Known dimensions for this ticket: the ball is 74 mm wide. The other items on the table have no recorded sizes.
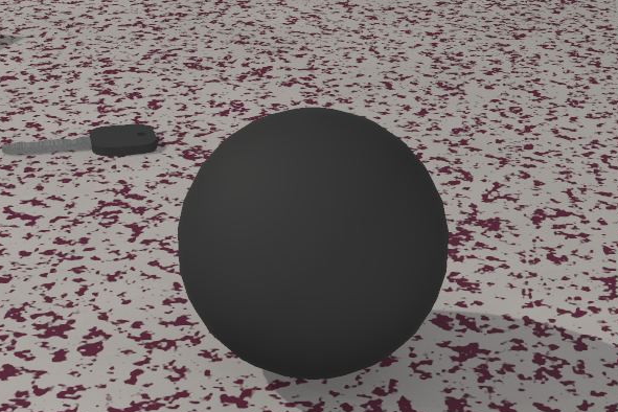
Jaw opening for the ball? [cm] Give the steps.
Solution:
Actual span ≈ 7.4 cm (your figure)
No estimate is needed, so the answer is 7.4 cm.
